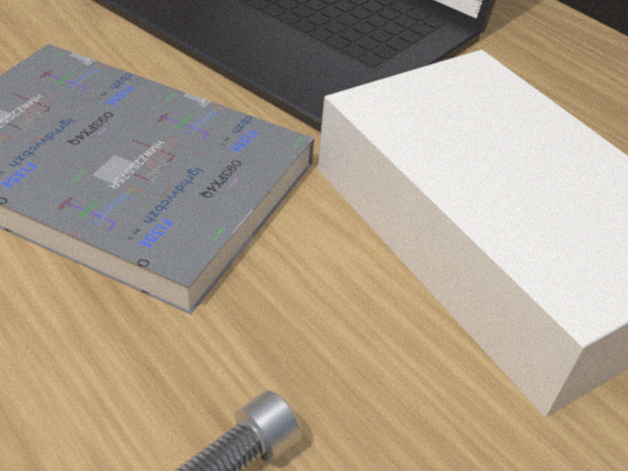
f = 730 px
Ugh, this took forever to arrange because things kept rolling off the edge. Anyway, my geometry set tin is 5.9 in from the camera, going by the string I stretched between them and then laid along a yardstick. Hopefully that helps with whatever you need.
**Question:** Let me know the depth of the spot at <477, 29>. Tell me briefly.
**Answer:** Roughly 26.5 in.

